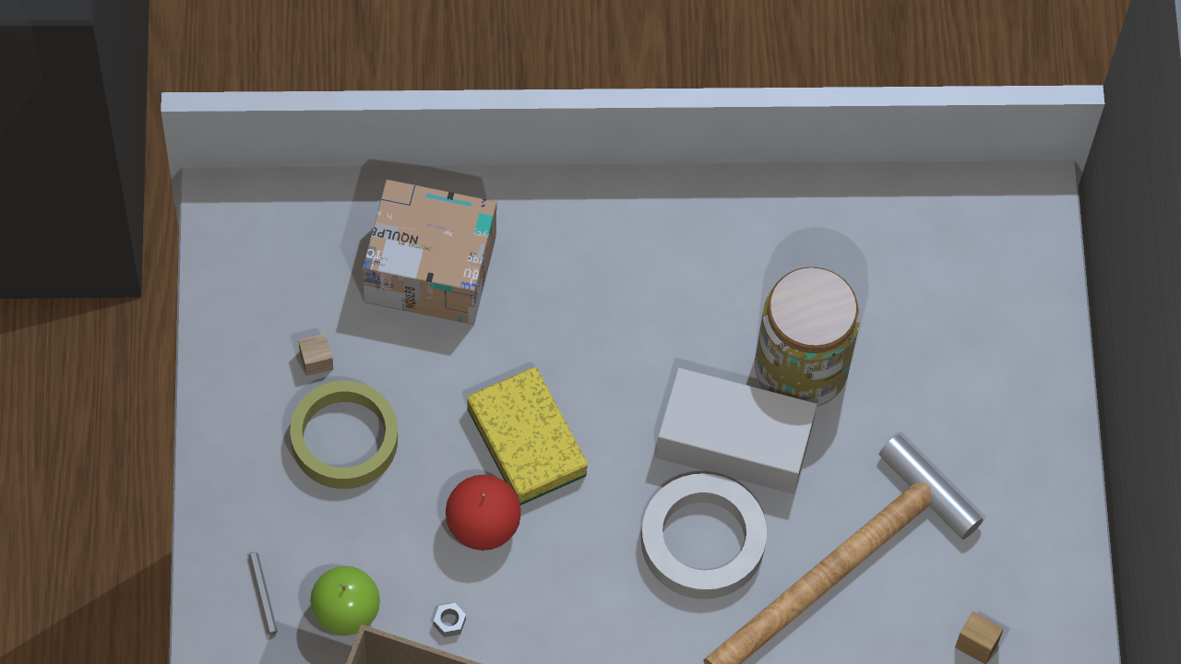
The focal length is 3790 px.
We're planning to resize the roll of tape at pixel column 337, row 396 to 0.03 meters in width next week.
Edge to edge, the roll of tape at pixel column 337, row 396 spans 0.1 meters.
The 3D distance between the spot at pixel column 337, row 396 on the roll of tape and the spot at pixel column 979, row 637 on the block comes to 0.63 meters.
